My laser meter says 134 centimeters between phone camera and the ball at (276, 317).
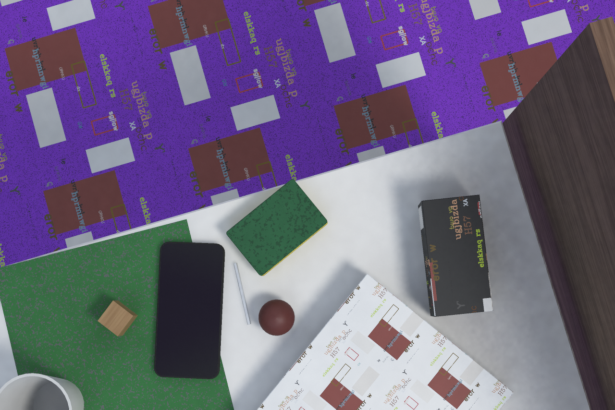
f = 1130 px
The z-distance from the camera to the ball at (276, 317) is 134 centimeters.
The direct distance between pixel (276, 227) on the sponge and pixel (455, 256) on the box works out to 22 centimeters.
